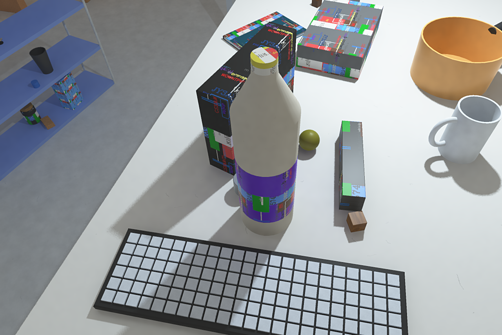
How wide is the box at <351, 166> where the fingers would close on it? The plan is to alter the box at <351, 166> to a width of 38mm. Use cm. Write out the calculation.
Distance ≈ 65.6 cm
Endpoints: (339, 165), (363, 165)
Apparent size = 363 - 339 = 24 px
Focal length ≈ 390 px
True size = distance × apparent size / focal length = 65.6 × 24 / 390 = 4.0 cm
